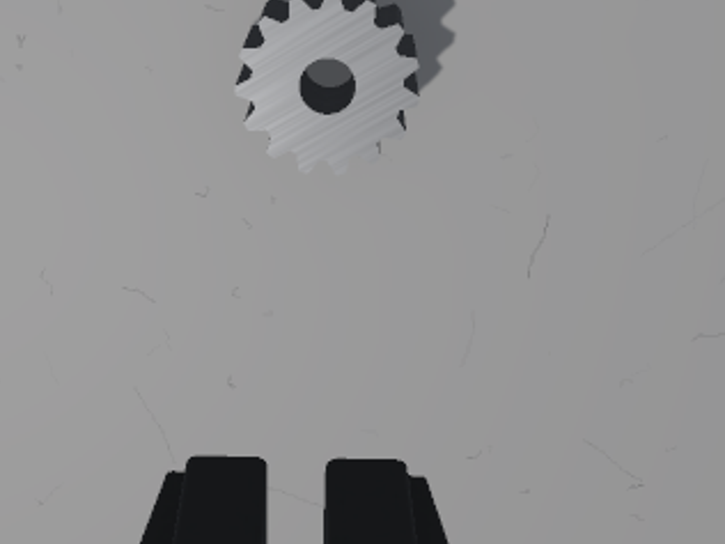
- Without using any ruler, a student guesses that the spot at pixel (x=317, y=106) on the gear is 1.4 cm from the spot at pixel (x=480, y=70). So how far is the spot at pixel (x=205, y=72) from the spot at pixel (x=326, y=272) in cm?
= 4
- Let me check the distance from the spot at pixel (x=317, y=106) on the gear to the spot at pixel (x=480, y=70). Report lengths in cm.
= 2.9
